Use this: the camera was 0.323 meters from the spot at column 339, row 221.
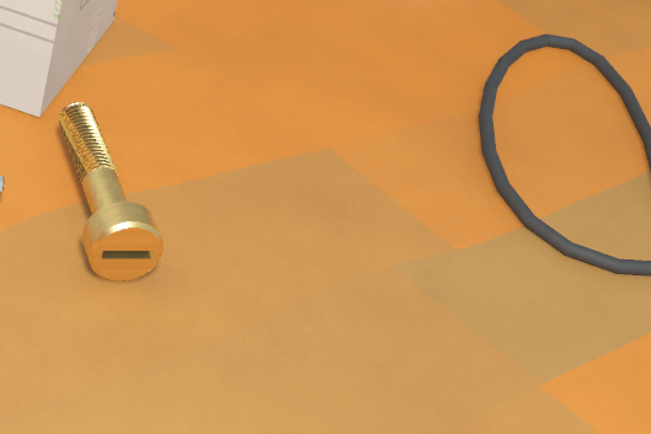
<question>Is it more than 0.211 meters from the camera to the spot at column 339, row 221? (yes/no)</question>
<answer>Yes</answer>
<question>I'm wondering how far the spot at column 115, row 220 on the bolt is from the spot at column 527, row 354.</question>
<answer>0.073 meters</answer>
